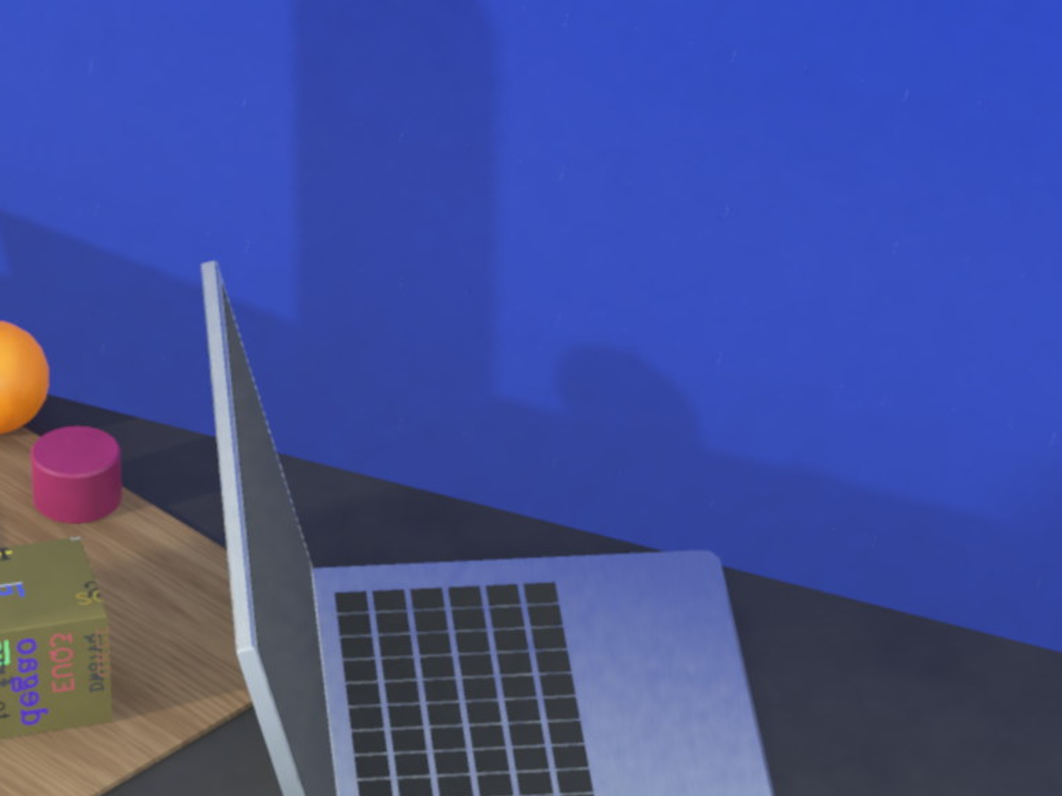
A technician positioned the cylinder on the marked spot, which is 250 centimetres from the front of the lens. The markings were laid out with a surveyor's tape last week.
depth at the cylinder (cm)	250
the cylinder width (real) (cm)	5
